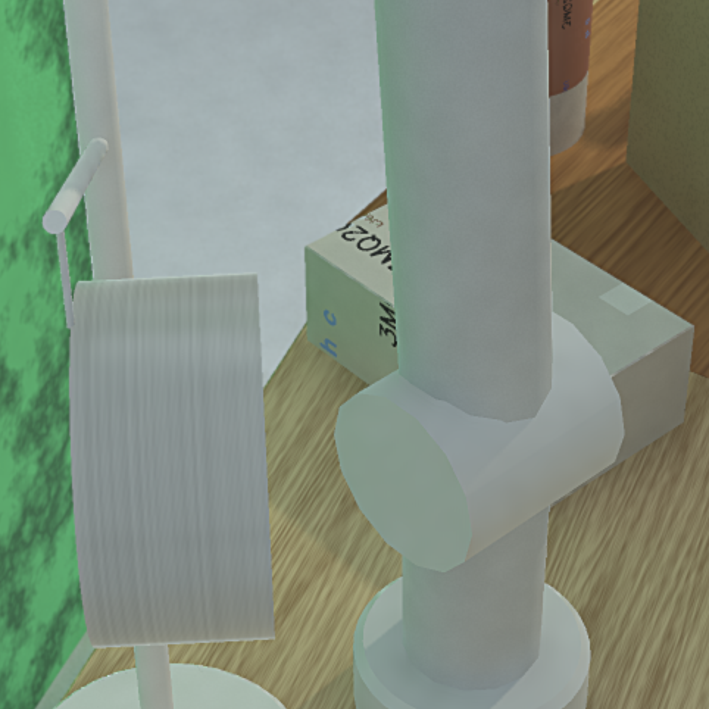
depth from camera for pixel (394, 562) approx. 939 millimetres
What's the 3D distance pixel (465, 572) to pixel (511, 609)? approx. 30 millimetres
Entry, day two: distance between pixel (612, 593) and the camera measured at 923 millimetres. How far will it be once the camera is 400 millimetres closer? 523 millimetres
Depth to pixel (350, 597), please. approx. 922 millimetres
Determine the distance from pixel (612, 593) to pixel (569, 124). approx. 348 millimetres
